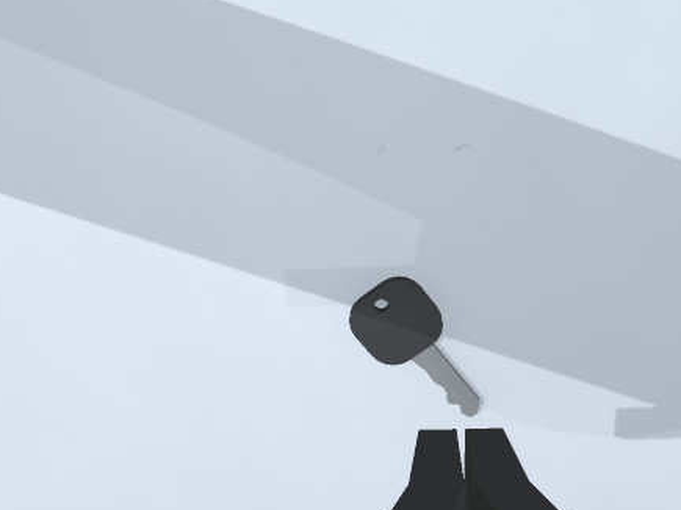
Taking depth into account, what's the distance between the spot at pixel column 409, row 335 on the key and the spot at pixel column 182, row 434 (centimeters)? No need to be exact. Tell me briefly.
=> Roughly 8cm.
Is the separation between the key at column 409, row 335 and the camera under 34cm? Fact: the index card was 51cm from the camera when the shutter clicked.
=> yes
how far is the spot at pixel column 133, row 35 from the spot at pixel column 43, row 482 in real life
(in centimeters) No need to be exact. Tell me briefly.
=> Just about 14cm.
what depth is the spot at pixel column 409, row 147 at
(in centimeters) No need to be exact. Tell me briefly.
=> Depth: 21cm.
